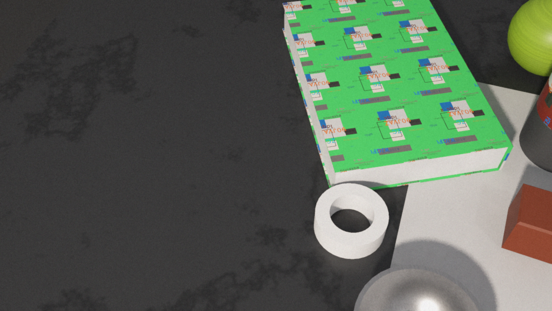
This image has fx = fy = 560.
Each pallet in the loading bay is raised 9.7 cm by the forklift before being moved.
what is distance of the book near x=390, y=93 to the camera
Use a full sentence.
The camera sees the book near x=390, y=93 at a depth of 45.3 cm.
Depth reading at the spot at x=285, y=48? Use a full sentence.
The spot at x=285, y=48 sits 53.5 cm from the camera.
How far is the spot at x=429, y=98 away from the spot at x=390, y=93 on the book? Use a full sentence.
The direct distance between the spot at x=390, y=93 on the book and the spot at x=429, y=98 works out to 3.2 cm.
